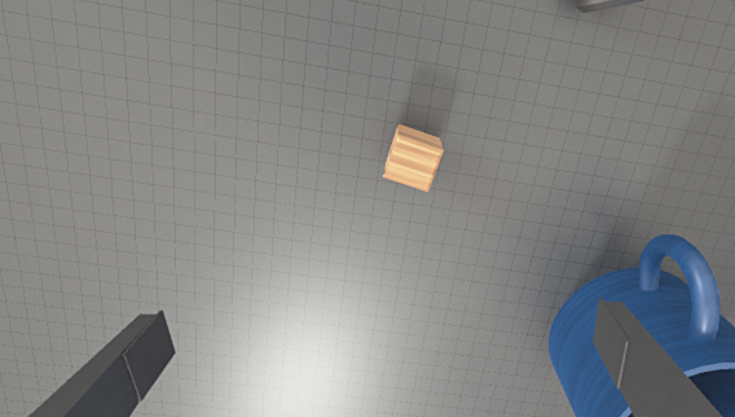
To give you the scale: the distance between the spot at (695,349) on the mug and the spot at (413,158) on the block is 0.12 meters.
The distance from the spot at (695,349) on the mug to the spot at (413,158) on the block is 0.12 meters.
